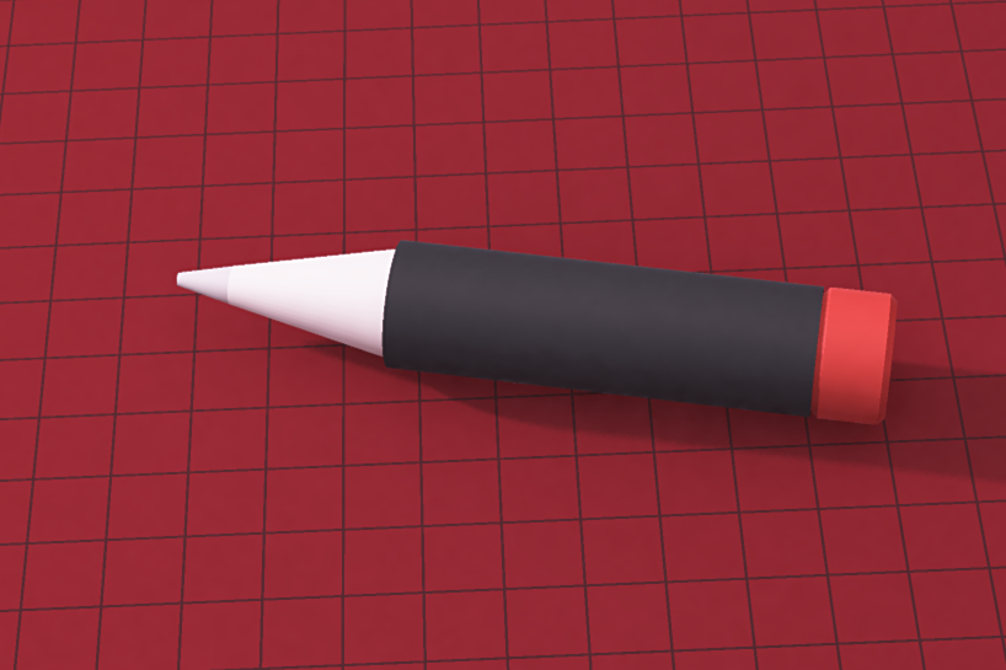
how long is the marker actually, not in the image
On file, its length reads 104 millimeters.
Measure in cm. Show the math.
Physical size = 10.4 cm (as stated)
There's nothing to calculate: the length is 10.4 cm.
